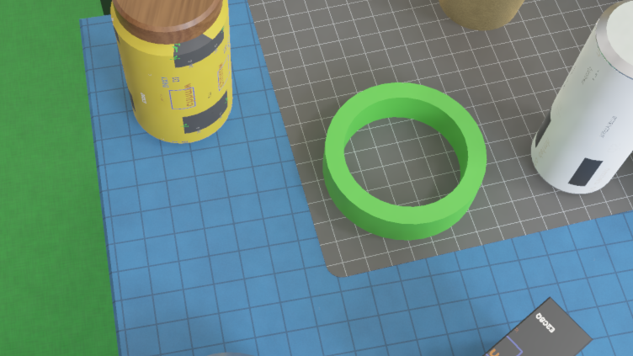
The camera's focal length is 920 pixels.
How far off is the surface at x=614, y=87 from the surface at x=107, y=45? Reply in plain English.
My estimate is 32.7 centimetres.
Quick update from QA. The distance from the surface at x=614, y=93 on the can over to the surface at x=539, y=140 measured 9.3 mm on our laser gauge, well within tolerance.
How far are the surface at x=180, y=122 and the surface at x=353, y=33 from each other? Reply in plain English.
Straight line: 14.7 centimetres.
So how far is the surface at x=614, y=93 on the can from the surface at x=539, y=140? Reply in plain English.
That 9.3 mm doesn't fit this picture. I'd estimate 9.3 centimetres.
